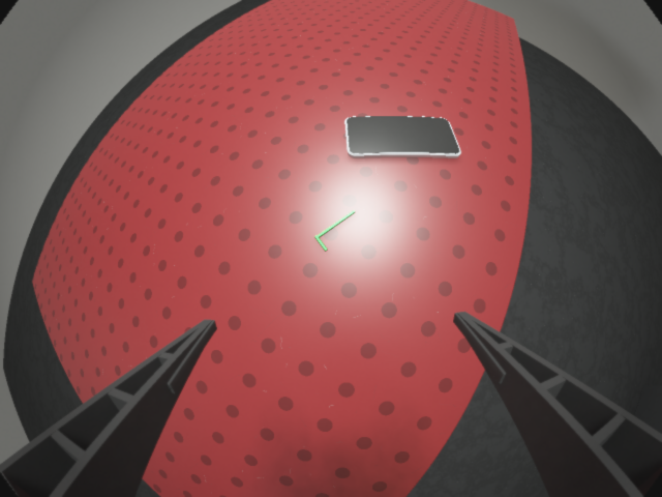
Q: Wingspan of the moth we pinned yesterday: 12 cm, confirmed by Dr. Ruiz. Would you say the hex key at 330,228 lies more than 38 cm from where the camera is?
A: no
